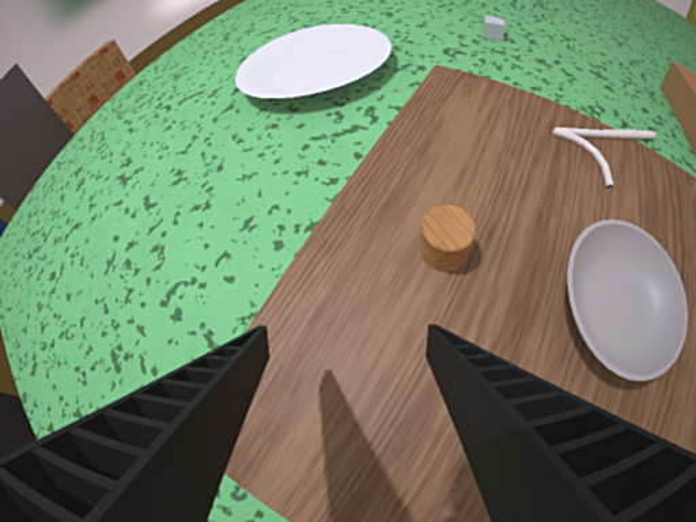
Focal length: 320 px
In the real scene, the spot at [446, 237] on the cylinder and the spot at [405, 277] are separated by 3.6 centimeters, point to point.
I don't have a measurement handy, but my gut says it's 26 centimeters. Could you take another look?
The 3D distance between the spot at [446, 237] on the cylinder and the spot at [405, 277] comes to 3.6 centimeters.
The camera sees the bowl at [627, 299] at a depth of 14.6 centimeters.
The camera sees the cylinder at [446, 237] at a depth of 16.1 centimeters.
